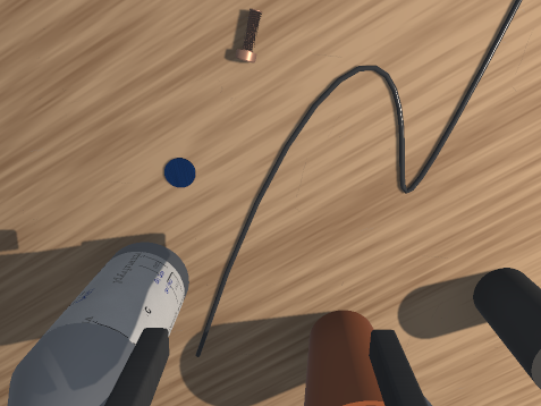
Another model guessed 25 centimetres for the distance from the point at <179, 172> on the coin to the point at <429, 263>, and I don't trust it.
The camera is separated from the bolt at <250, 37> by 23.4 centimetres.
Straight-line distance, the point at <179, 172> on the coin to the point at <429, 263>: 18.8 centimetres.
